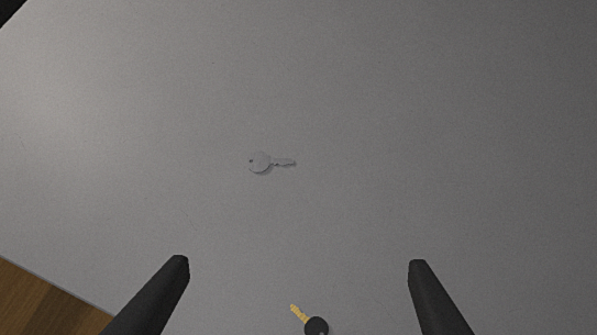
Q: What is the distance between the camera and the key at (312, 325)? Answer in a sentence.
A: The z-distance from the camera to the key at (312, 325) is 39.5 centimetres.
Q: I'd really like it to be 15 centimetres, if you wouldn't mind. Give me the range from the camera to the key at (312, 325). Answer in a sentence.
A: Along the camera's viewing axis, the key at (312, 325) is 39.5 centimetres out.
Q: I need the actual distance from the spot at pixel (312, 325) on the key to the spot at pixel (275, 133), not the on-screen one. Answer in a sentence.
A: The 3D distance between the spot at pixel (312, 325) on the key and the spot at pixel (275, 133) comes to 20 centimetres.
